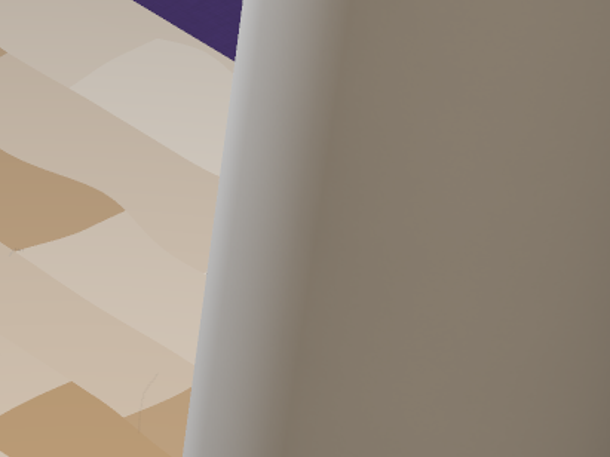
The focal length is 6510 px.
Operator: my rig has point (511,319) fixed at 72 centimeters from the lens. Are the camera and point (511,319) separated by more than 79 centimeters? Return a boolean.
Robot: false
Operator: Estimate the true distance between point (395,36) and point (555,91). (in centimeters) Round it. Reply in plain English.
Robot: The segment joining point (395,36) and point (555,91) has a length of 2 centimeters.
